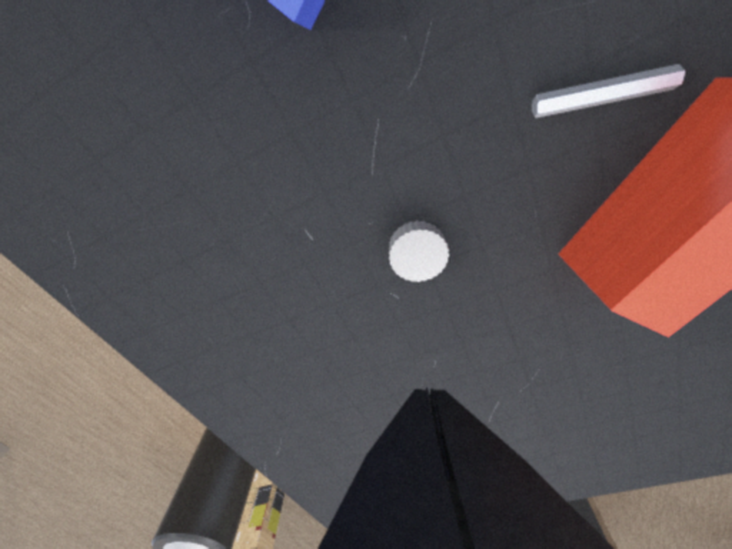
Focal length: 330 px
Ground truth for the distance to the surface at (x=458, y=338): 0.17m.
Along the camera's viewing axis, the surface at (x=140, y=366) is 0.19m out.
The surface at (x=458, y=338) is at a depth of 0.17m.
